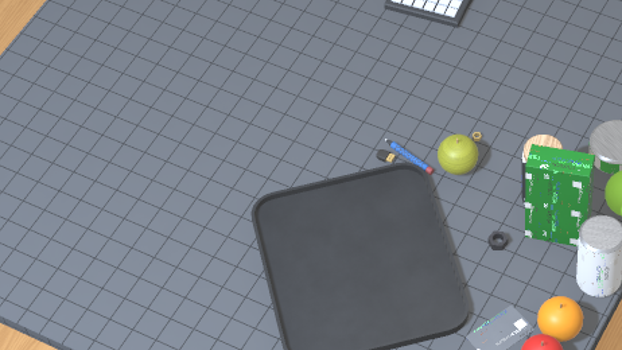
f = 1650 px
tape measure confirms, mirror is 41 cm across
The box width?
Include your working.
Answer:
Distance from the camera ≈ 236.1 cm
Edge pixels: (525, 193), (591, 197)
Size in pixels = √((591 - 525)² + (197 - 193)²) = 66 px
Physical size = distance from the camera × size in pixels / focal length = 236.1 × 66 / 1650 = 9.4 cm
